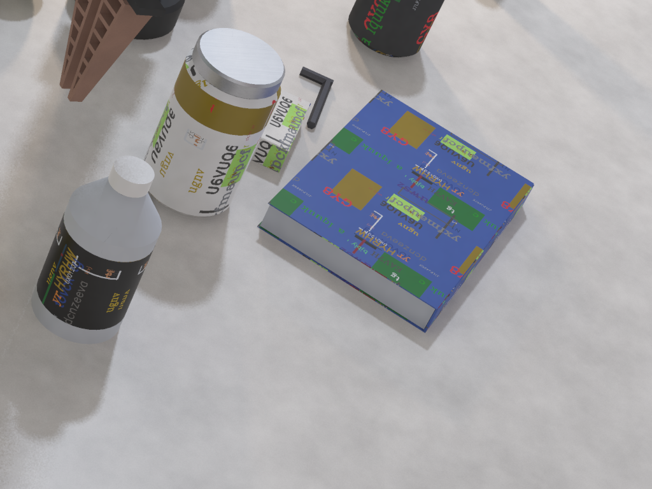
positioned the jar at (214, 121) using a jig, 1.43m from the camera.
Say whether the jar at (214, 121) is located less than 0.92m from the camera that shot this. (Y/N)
N
